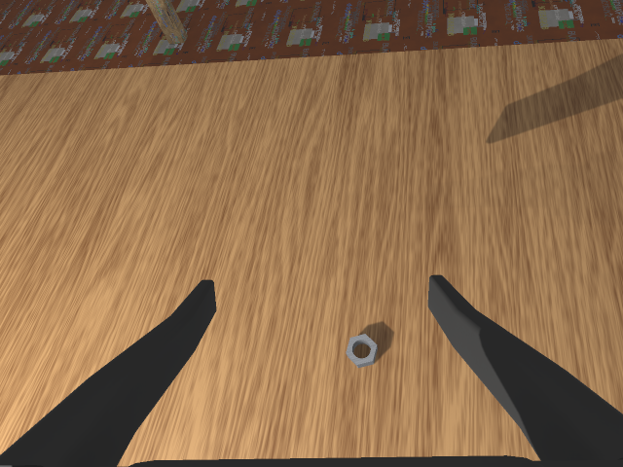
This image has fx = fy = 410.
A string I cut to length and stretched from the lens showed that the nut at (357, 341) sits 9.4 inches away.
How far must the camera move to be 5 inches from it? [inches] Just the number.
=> 4.4
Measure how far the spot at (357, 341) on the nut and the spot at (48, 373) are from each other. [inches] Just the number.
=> 8.3
